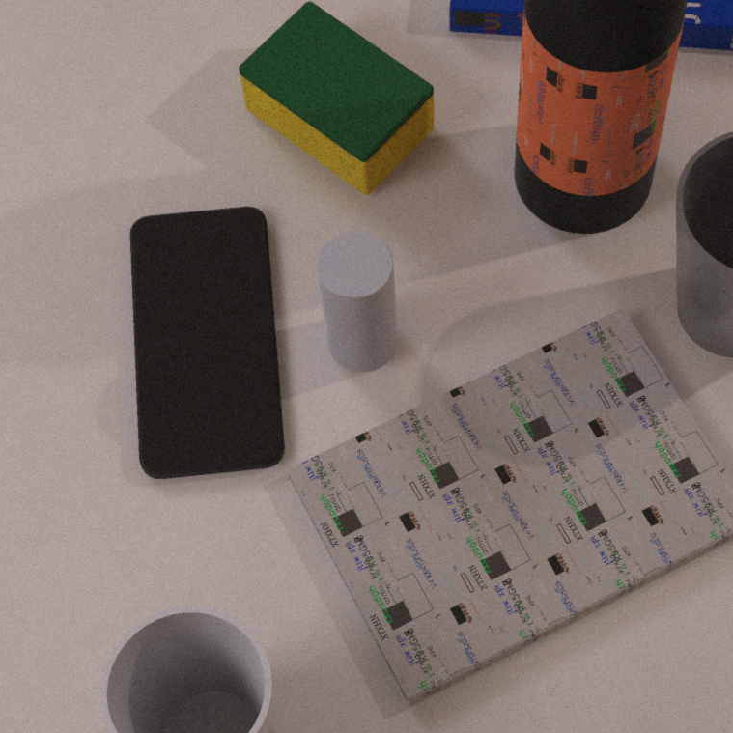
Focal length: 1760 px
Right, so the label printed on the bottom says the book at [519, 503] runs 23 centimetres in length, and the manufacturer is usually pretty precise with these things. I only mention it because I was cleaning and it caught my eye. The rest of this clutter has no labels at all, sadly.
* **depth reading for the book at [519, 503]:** 103.4 centimetres
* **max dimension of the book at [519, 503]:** 23 centimetres
